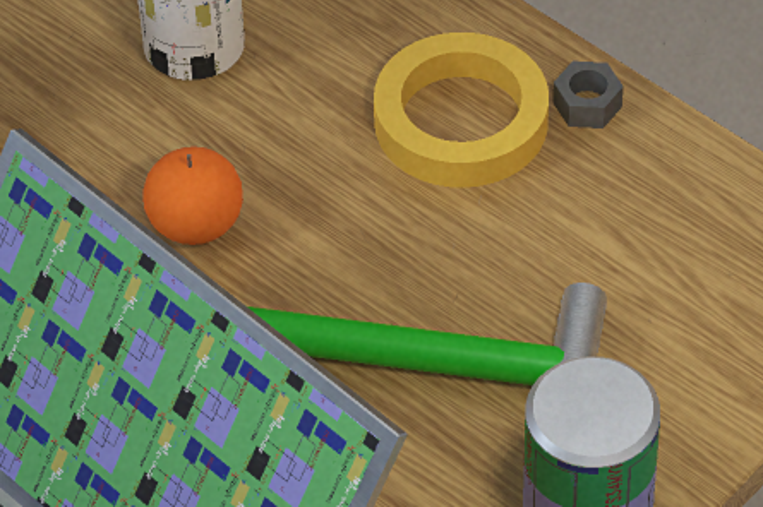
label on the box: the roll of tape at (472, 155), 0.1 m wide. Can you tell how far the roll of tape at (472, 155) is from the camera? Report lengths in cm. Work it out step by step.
Actual size = 10.0 cm (as stated)
Endpoints: (374, 110), (547, 110)
Size in the image = 547 - 374 = 173 px
Focal length ~ 3060 px
Depth = focal length * actual size / size in the image = 3060 * 10.0 / 173 = 176.9 cm
